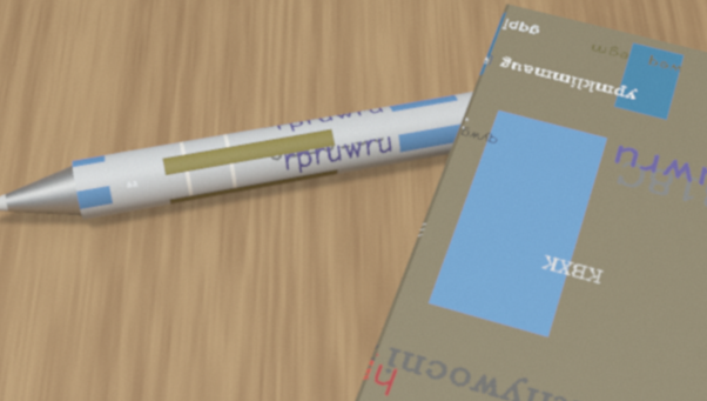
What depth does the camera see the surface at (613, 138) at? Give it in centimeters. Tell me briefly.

It's roughly 26.3 centimetres from the lens.

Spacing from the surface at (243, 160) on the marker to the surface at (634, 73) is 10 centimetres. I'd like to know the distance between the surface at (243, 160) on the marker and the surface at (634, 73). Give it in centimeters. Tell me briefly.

It's 10 centimetres.

